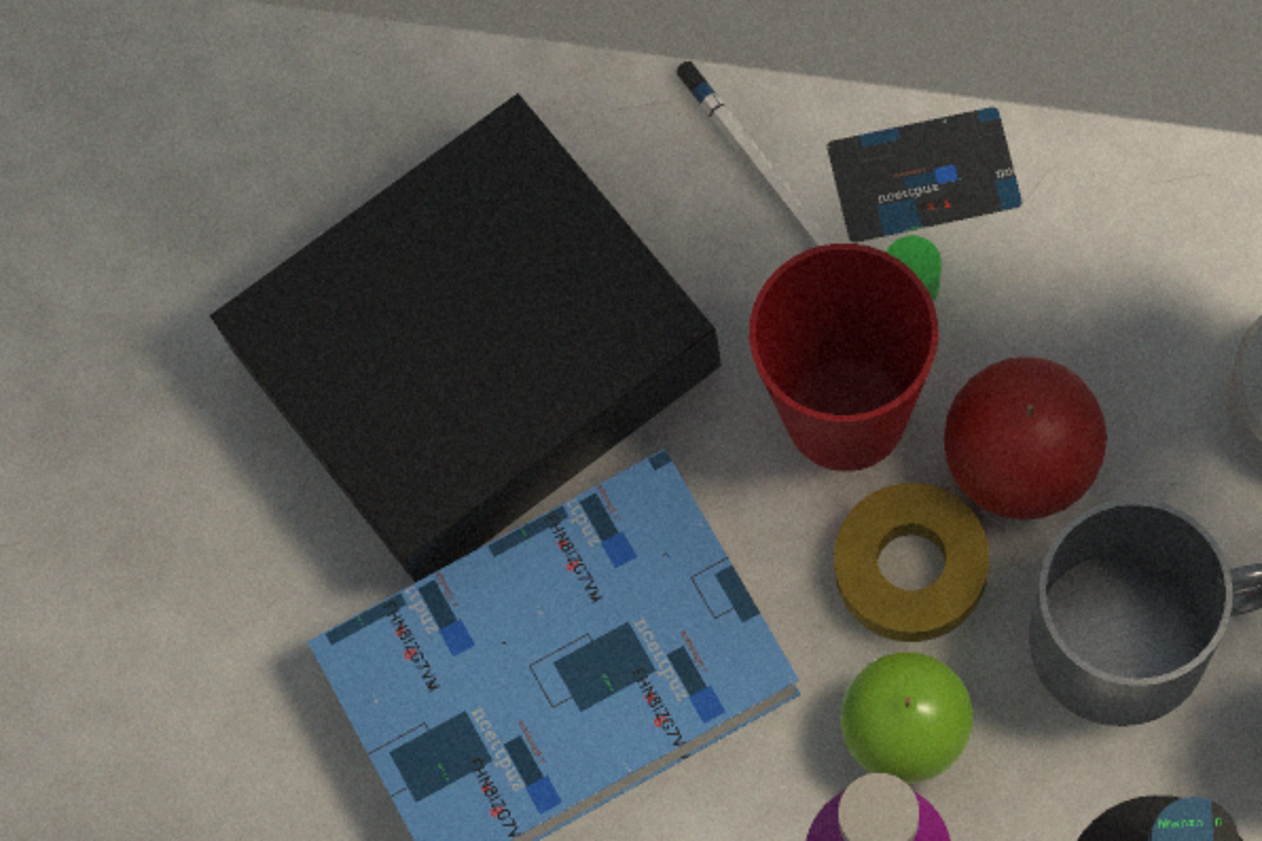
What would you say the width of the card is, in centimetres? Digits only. 5
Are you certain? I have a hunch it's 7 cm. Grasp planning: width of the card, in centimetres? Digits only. 5
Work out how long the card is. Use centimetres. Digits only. 8
